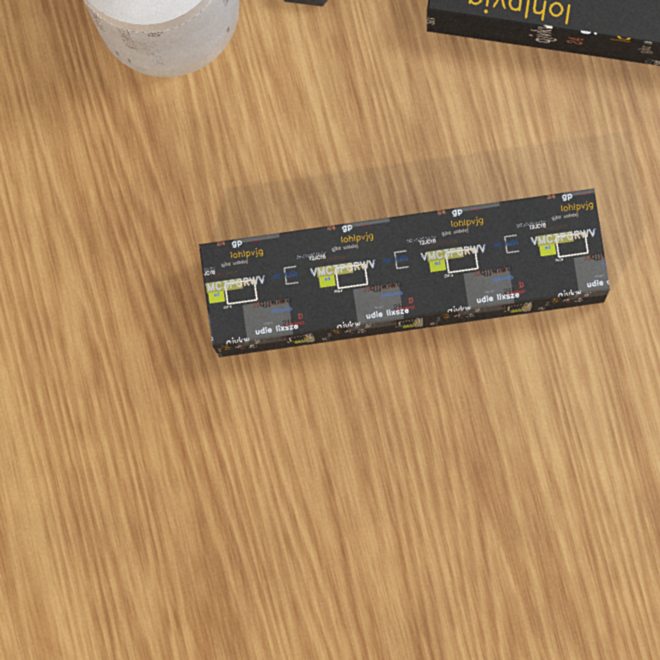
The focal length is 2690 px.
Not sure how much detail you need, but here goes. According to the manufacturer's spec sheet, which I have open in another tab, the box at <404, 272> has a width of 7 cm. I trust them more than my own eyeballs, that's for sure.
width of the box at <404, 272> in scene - 7 cm
